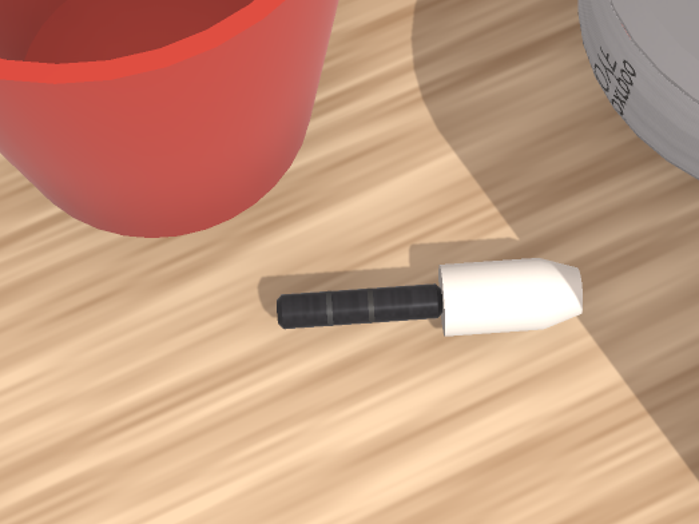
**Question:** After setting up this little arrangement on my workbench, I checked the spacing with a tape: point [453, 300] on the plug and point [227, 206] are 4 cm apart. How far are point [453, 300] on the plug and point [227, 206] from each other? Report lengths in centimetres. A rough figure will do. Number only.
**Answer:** 4

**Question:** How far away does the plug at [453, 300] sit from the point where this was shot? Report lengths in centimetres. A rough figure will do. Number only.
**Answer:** 25

